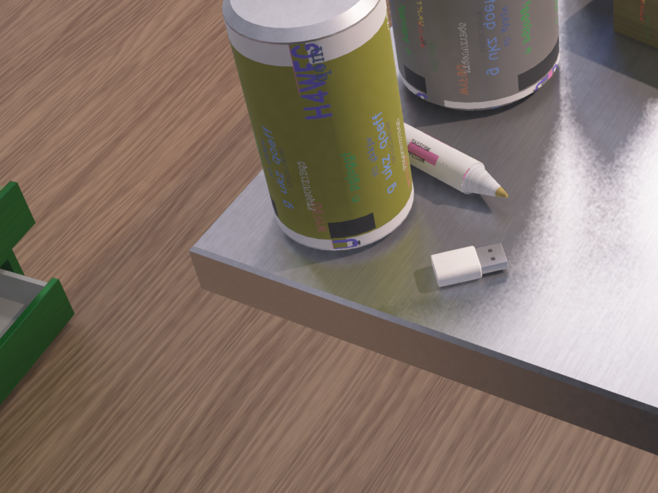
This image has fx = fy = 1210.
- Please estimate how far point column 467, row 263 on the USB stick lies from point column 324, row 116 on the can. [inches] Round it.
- 4 in.
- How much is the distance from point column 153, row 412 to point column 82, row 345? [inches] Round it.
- 7 in.
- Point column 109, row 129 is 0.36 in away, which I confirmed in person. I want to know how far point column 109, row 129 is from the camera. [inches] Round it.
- I think there's been a mix-up: it looks like 84 in, not 0.36 in.
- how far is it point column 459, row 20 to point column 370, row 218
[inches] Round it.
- 4 in.
